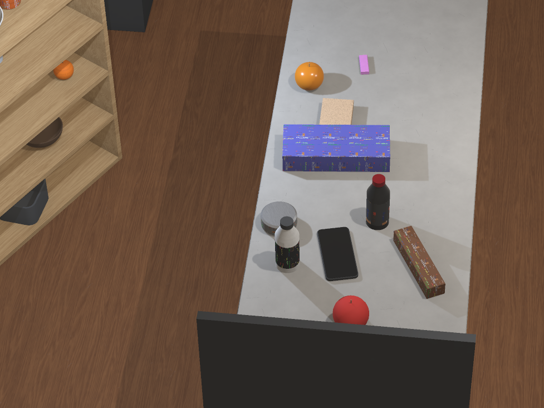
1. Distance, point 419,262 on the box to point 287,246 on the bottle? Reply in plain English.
Measured in 3D, the distance from point 419,262 on the box to point 287,246 on the bottle is 0.31 metres.
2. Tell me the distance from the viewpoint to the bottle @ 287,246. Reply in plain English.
The bottle @ 287,246 has a depth from the camera of 4.04 metres.
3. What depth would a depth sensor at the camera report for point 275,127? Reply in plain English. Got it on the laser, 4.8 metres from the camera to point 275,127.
Measured from the camera, point 275,127 is 4.8 metres away.
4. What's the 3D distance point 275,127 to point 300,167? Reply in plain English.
The segment joining point 275,127 and point 300,167 has a length of 0.18 metres.
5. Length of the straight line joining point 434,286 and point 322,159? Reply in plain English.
As the crow flies, point 434,286 to point 322,159 is 0.5 metres.
